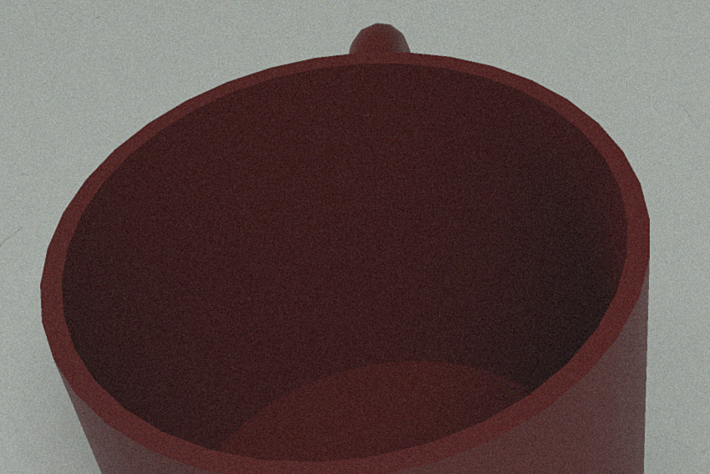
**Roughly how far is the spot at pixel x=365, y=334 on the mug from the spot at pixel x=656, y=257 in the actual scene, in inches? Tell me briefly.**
The distance is about 2.6 in.

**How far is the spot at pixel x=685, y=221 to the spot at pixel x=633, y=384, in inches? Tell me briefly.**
Approximately 4.5 in.

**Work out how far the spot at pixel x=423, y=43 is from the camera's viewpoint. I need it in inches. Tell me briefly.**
The camera is 13.9 in from the spot at pixel x=423, y=43.

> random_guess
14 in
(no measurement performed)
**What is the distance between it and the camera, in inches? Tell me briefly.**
It's about 13.9 in away.

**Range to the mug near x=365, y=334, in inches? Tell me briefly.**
The mug near x=365, y=334 sits about 10.5 in away.

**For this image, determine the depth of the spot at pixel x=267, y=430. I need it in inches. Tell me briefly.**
It's 10.4 in away.

